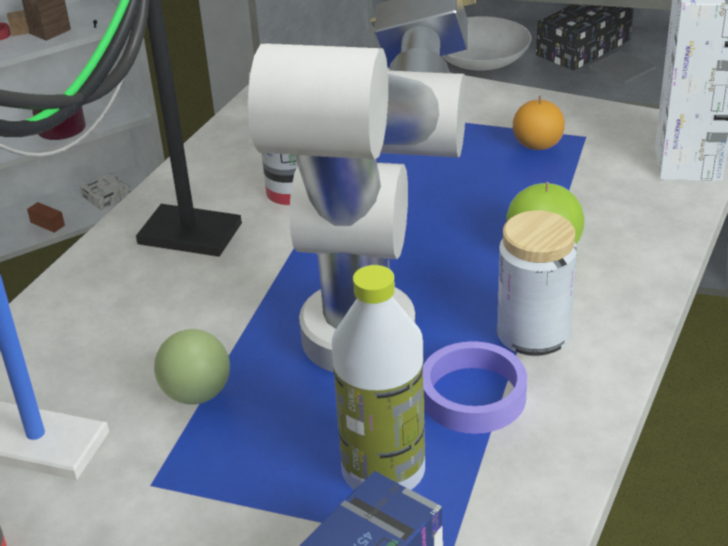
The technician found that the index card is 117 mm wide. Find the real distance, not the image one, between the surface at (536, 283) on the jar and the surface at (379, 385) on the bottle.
Roughly 215 mm.
